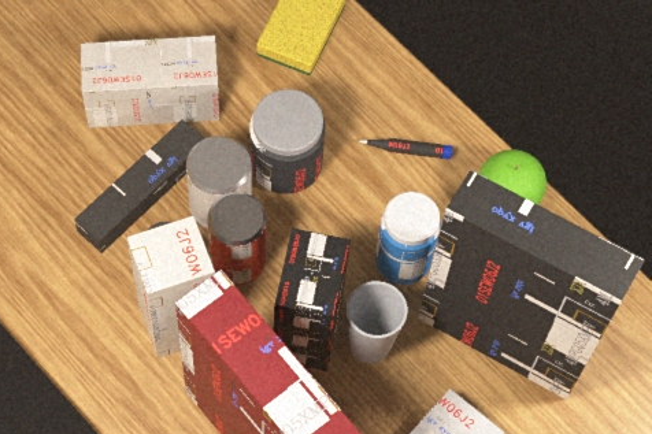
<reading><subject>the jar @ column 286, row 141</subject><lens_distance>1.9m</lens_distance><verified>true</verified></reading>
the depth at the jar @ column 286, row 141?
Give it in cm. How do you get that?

Depth = 190.0 cm (given)
There's nothing to calculate: the depth is 190.0 cm.
